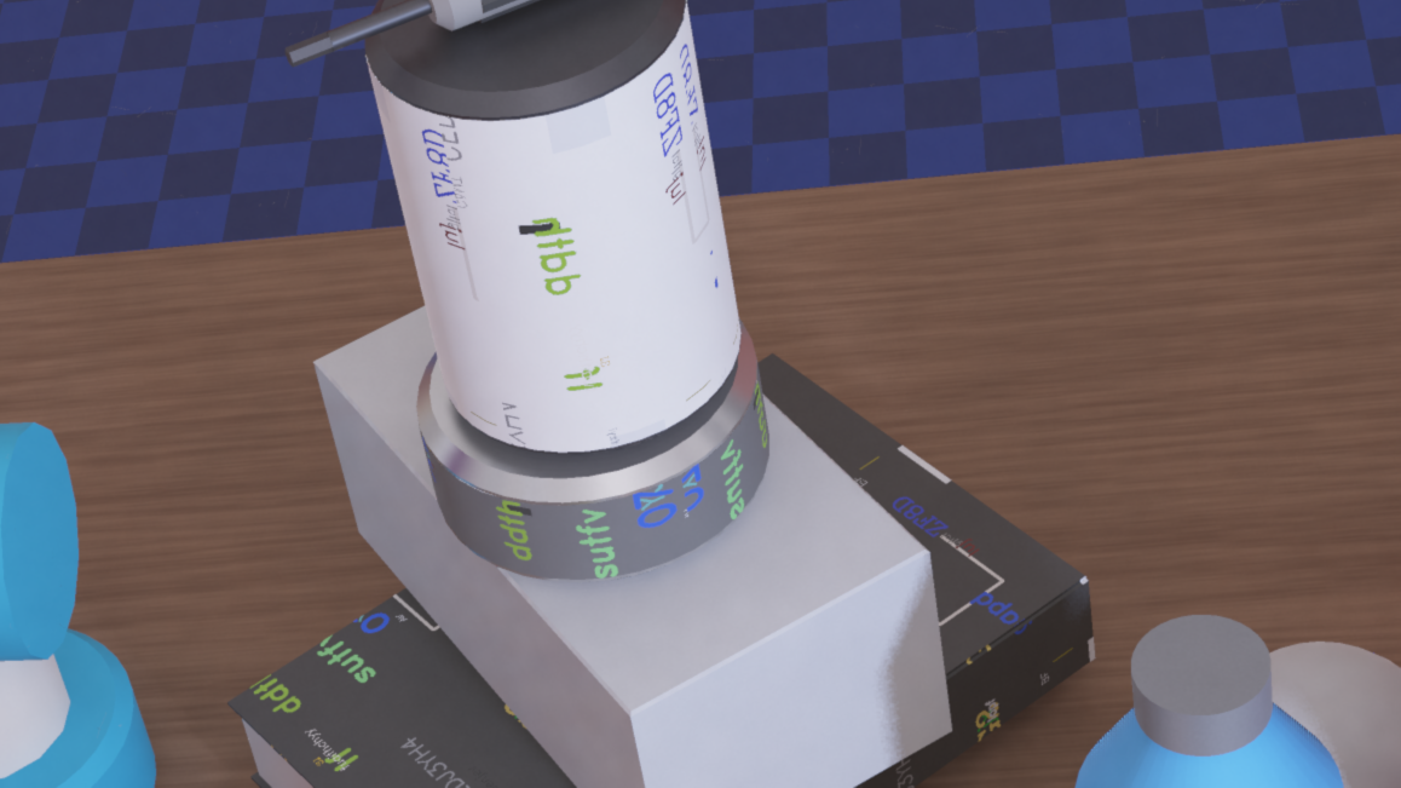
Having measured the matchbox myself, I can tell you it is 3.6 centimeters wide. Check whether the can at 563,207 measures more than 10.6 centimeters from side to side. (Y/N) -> N
